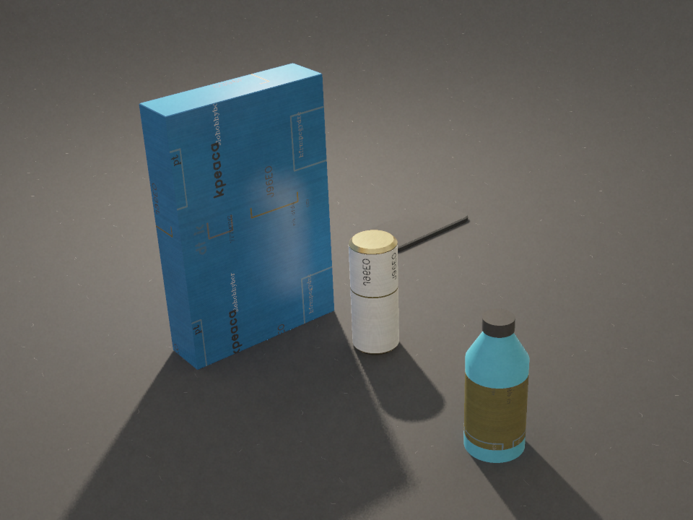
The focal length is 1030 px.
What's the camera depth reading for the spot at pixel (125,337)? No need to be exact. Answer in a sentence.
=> I'd say 1.21 m.
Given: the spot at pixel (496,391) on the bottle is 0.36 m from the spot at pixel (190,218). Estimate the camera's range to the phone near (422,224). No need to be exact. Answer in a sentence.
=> The depth is 1.42 m.
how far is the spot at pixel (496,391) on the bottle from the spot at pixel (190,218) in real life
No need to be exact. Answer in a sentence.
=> The answer is 0.36 m.
